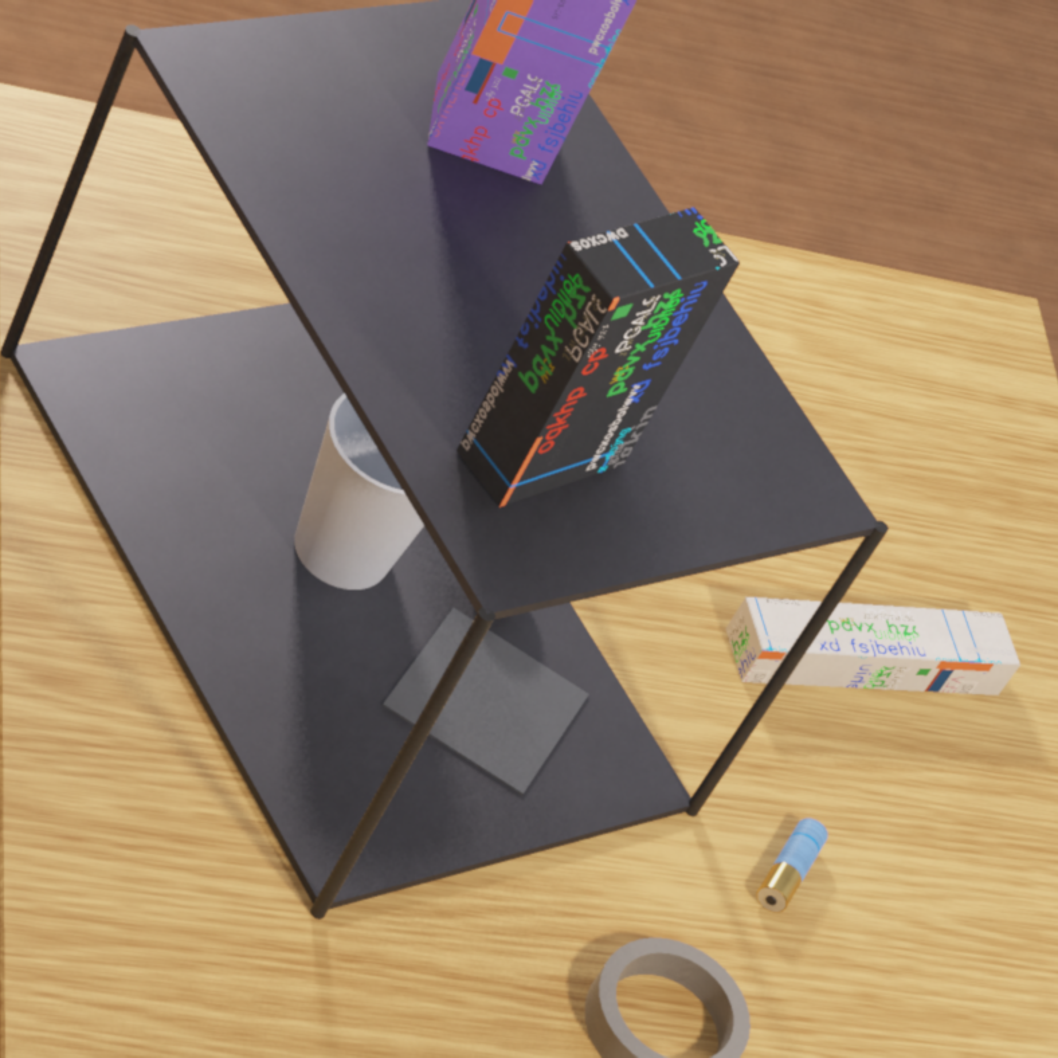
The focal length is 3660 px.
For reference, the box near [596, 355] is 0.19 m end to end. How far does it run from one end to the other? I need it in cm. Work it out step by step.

Physical size = 19.0 cm (given)
So the length is 19.0 cm.
